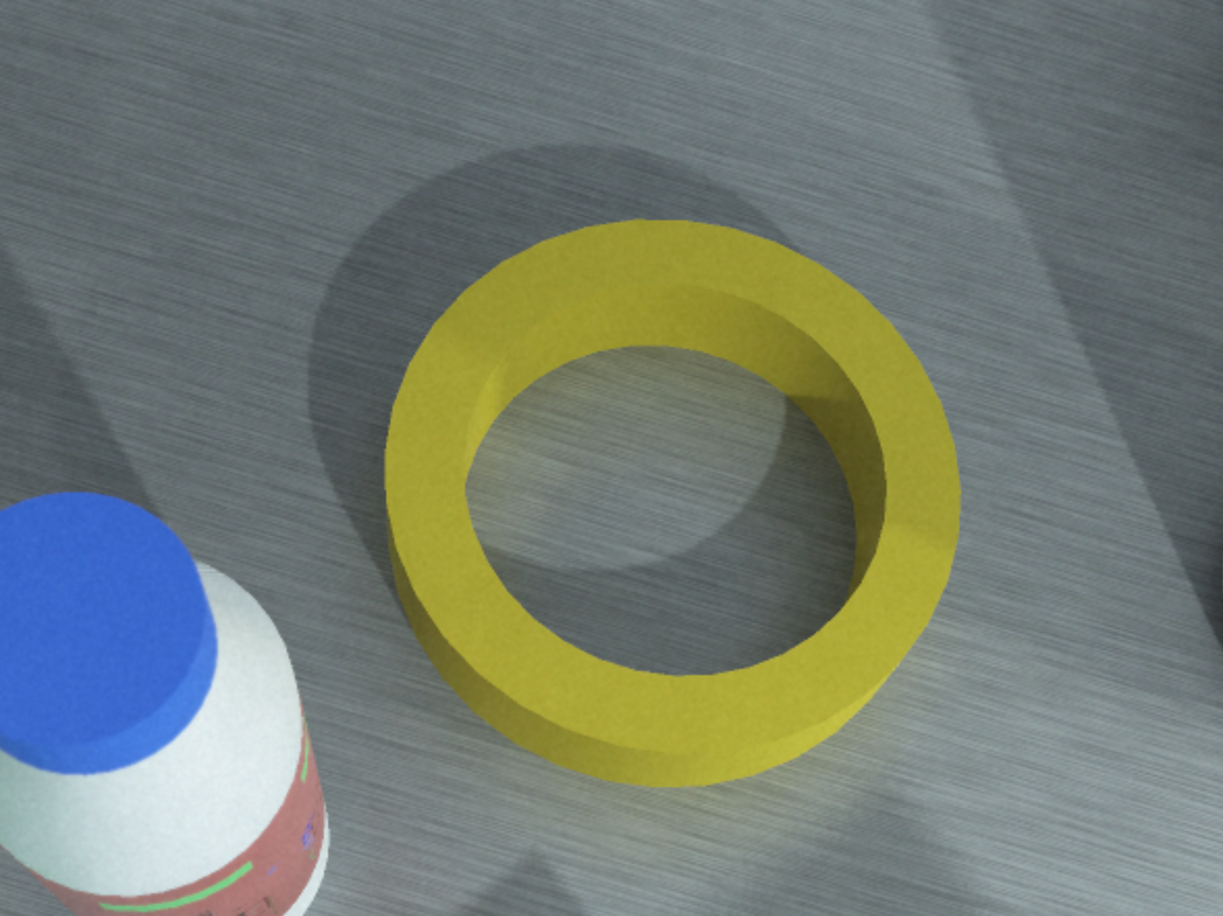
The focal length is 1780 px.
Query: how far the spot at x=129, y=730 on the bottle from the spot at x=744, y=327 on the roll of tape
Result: ~17.6 cm
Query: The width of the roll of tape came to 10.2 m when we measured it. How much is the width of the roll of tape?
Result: It looks closer to 10.2 cm, so I'd double-check that 10.2 m.
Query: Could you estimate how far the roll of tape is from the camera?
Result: Roughly 33.9 cm from the viewpoint.
